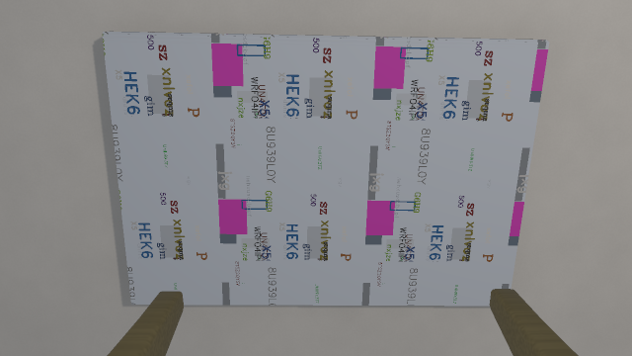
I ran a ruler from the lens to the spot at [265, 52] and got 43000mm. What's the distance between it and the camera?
It looks closer to 221mm, so I'd double-check that 43000mm.
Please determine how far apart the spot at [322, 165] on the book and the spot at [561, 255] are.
145mm
